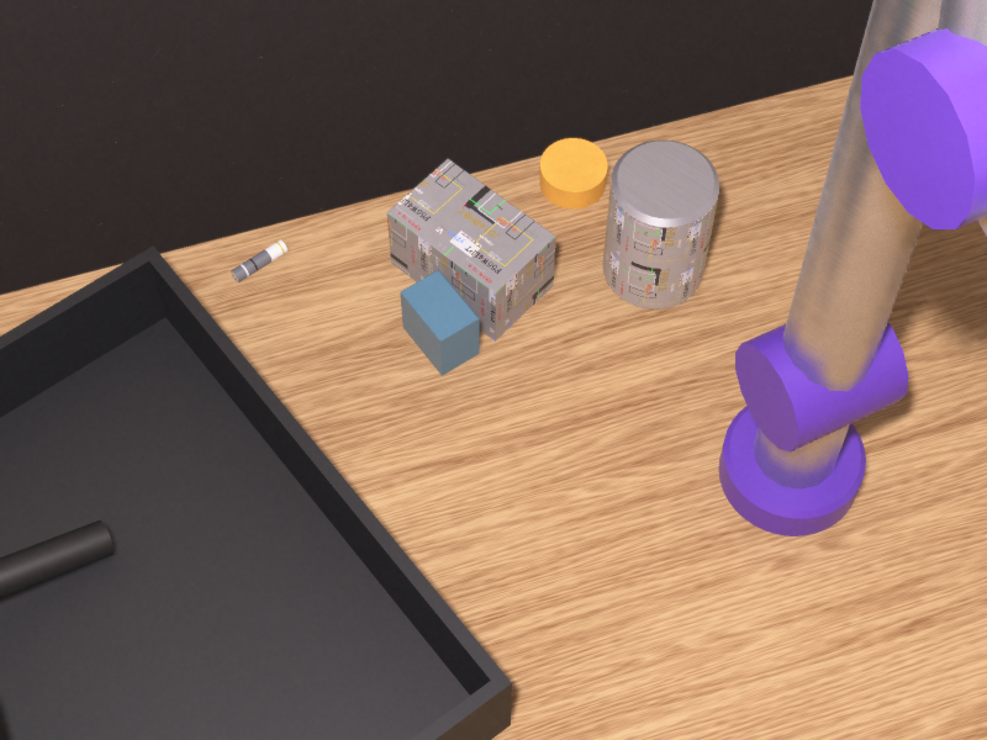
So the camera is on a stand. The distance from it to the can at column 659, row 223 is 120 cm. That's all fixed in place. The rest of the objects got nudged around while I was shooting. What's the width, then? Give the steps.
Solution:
Distance from the camera ≈ 120.0 cm, as given
Edge pixels: (607, 219), (711, 229)
Span in pixels = √((711 - 607)² + (229 - 219)²) = 104 px
Focal length ≈ 1760 px
Real span = distance from the camera · span in pixels / focal length = 120.0 · 104 / 1760 = 7.1 cm
